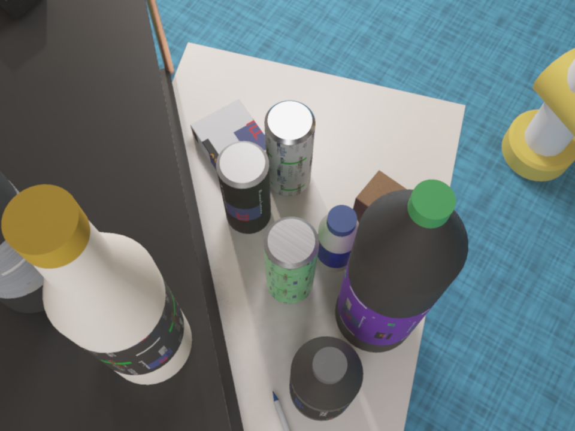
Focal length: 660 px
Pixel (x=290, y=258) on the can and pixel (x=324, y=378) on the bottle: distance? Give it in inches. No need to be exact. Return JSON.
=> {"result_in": 5}
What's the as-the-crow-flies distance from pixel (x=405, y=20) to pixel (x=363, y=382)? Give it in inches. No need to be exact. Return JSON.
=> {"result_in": 19}
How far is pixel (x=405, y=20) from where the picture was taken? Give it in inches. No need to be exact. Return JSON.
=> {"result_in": 35}
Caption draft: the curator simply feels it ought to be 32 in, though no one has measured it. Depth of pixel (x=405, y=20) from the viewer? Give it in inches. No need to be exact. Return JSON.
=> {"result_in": 35}
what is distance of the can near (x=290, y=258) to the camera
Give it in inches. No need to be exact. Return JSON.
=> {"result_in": 24}
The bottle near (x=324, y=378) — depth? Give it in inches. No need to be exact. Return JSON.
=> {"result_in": 22}
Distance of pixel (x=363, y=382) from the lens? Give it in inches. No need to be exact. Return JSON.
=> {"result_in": 28}
